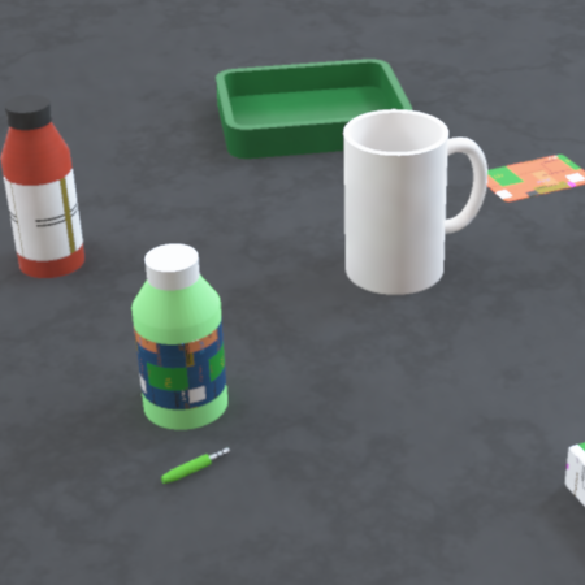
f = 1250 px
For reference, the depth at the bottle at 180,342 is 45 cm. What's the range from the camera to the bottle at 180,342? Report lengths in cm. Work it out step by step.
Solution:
Distance ≈ 45.0 cm (from the question)
No estimate is needed, so the answer is 45.0 cm.
